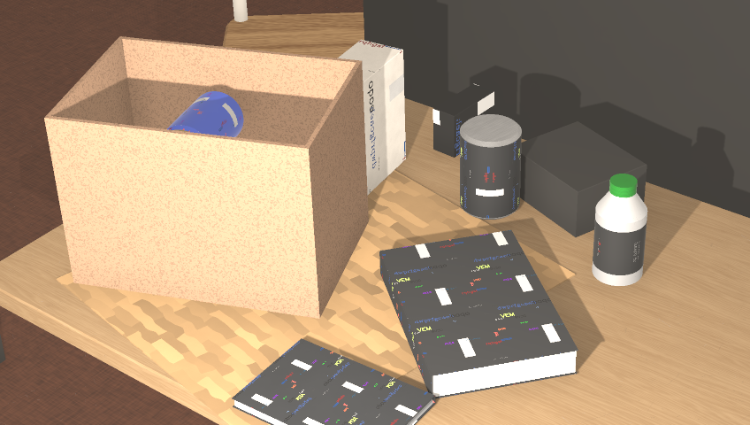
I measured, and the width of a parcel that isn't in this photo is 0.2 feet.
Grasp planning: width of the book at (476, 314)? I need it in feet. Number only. 0.5
